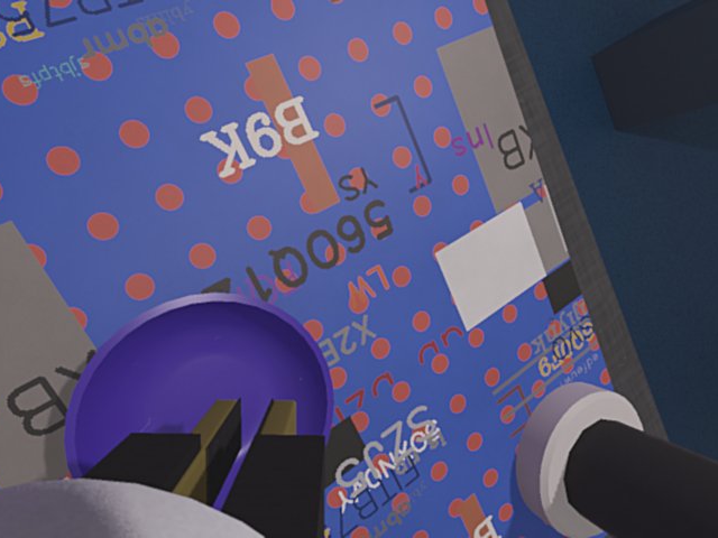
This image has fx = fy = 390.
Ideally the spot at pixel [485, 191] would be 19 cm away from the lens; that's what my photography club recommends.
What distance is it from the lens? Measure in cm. 22.3
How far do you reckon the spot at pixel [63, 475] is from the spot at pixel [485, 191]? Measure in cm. 23.5
